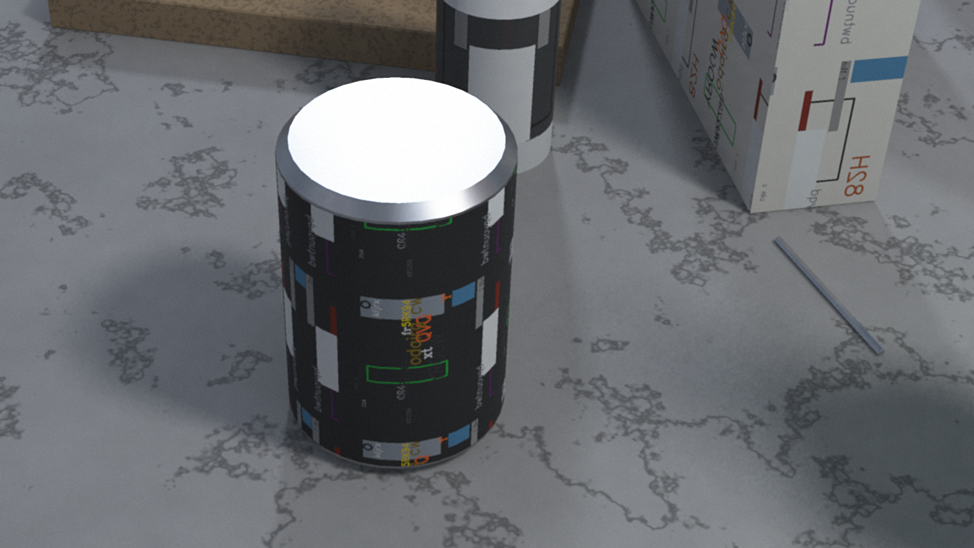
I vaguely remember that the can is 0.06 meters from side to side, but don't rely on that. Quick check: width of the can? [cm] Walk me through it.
Distance ≈ 52.2 cm
Edge pixels: (282, 279), (510, 266)
Span in the image = √((510 − 282)² + (279 − 266)²) = 228 px
Focal length ≈ 1670 px
True span = distance × span in the image ÷ focal length = 52.2 × 228 ÷ 1670 = 7.1 cm
